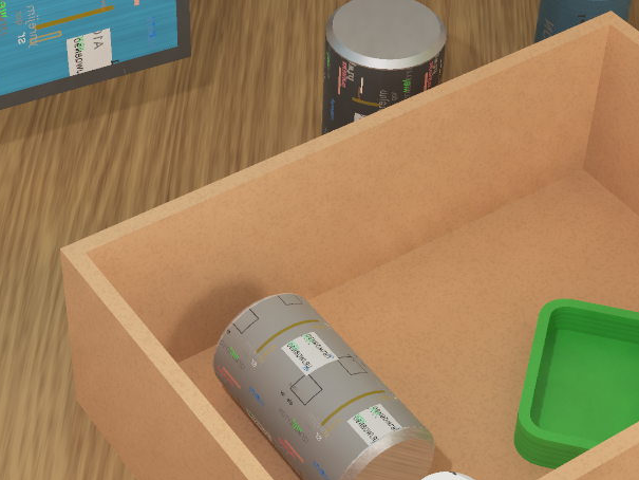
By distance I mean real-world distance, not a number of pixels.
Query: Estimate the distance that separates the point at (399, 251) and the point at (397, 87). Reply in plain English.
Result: Around 4 inches.
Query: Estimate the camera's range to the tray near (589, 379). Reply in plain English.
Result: The tray near (589, 379) sits about 37.5 inches away.
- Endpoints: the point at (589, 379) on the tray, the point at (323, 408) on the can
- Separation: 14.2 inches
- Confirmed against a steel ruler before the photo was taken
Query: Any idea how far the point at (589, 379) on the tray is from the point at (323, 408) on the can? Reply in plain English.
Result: 14.2 inches, as you mentioned.
